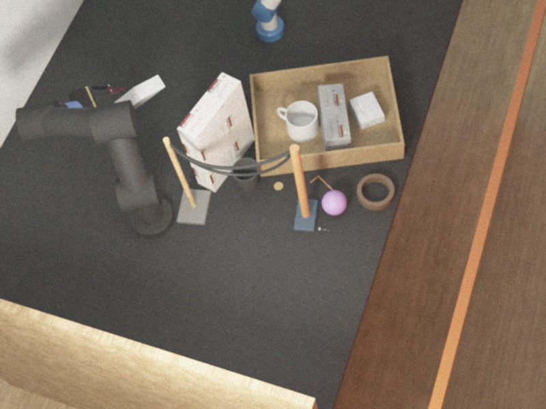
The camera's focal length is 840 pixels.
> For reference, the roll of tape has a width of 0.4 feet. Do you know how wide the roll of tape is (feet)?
0.4
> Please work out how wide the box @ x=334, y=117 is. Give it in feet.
0.3
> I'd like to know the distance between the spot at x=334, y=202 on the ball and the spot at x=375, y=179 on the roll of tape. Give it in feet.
0.6
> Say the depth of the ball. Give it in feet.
9
